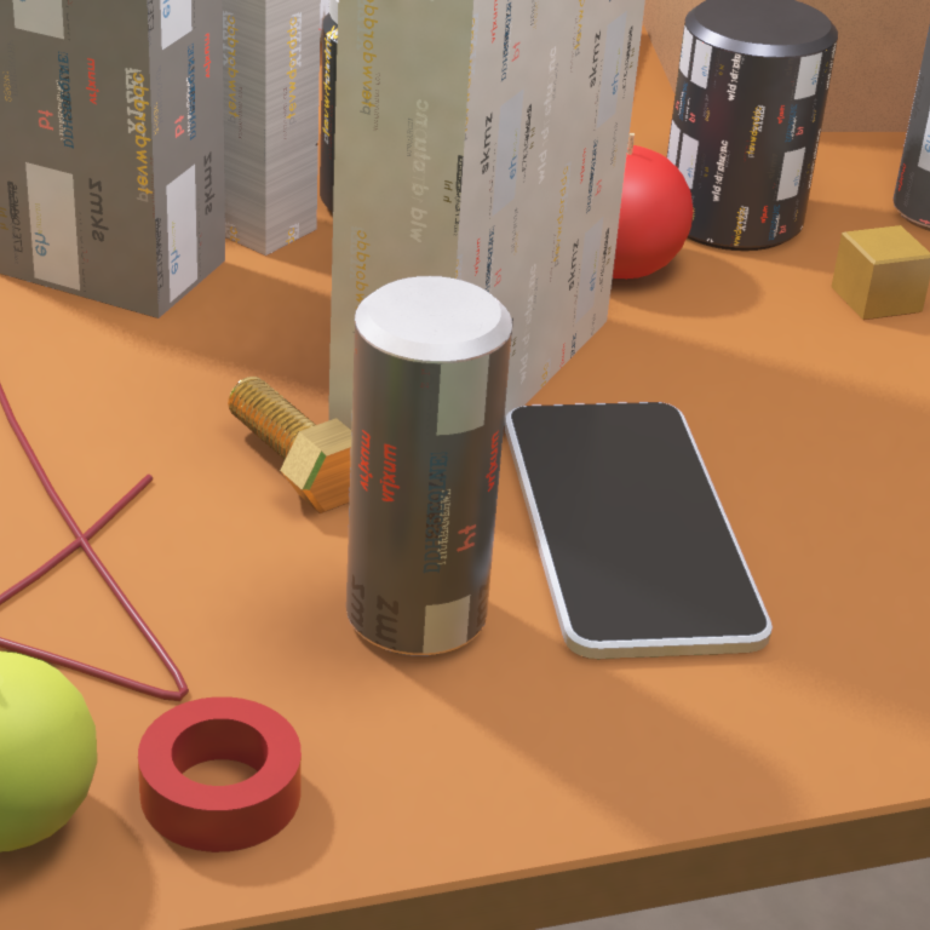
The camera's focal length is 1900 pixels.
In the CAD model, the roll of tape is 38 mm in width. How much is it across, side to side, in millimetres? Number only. 38
